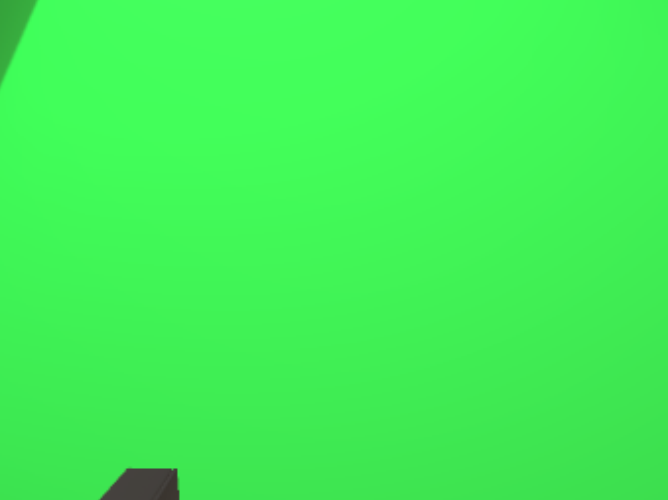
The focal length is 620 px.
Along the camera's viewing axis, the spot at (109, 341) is 18 centimeters out.
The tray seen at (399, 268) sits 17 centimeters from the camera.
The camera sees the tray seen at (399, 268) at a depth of 17 centimeters.
